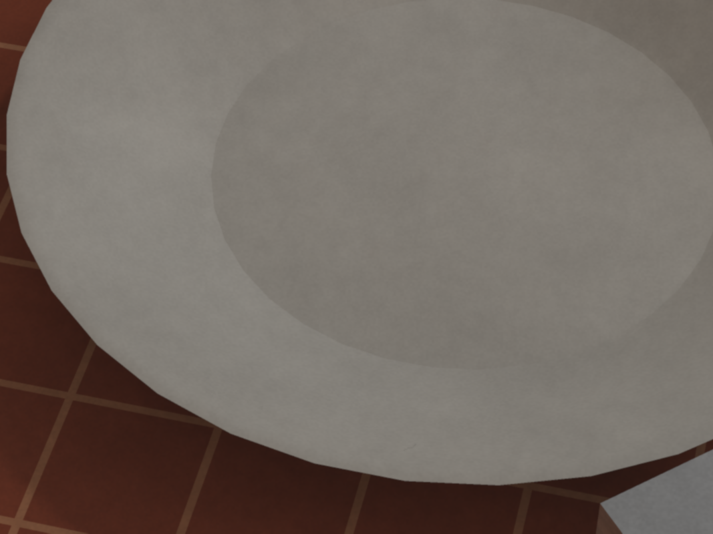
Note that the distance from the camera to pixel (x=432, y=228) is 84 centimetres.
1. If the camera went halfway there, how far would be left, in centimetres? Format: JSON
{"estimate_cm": 42}
